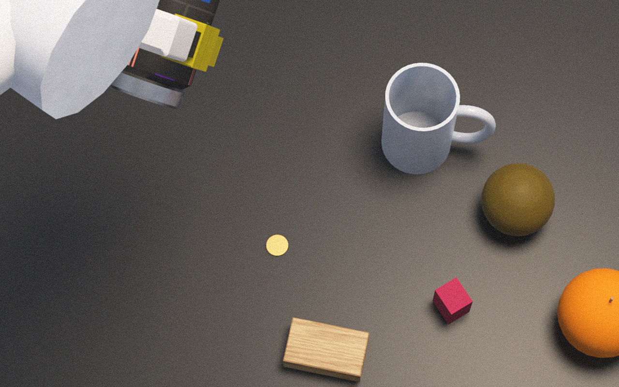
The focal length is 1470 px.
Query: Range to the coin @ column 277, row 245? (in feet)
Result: 4.5 ft.
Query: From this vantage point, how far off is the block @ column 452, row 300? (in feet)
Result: 4.3 ft.
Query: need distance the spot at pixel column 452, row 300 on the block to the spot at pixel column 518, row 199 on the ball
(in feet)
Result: 0.4 ft.
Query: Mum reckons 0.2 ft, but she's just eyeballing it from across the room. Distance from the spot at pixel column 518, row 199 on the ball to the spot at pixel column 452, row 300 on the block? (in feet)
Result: 0.4 ft.
